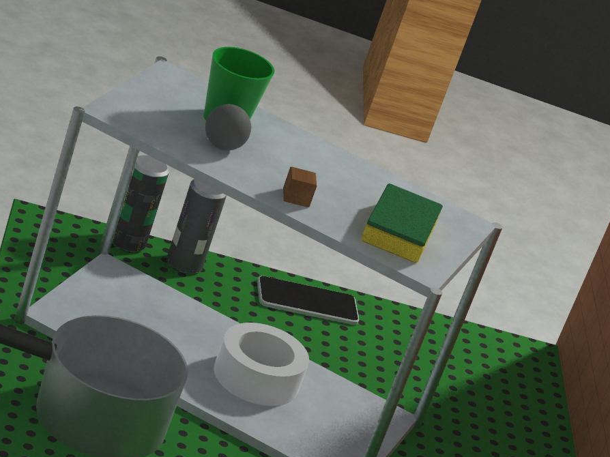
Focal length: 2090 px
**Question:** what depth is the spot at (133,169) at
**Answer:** It's about 2.81 m away.

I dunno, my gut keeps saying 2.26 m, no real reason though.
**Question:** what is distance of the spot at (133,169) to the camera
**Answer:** 2.81 m from the camera.

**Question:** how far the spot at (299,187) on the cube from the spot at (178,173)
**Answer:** I get 2.26 m.

